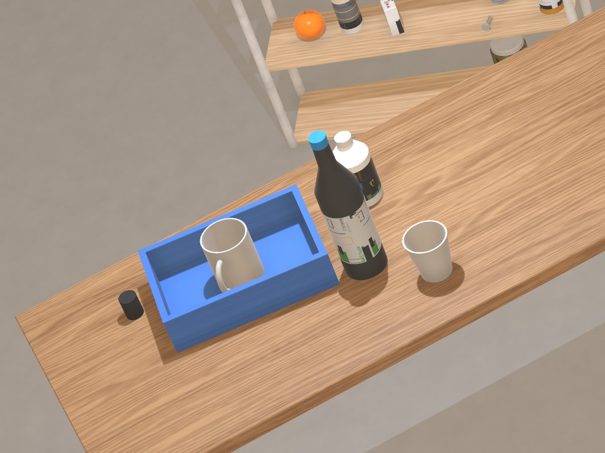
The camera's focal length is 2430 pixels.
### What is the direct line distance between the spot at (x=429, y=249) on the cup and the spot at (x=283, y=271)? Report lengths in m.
0.25 m

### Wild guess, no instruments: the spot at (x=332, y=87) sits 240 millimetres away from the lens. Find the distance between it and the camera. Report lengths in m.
5.82 m

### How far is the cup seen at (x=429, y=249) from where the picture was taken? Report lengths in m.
4.1 m

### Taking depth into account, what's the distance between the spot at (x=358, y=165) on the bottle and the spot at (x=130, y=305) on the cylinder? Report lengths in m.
0.46 m

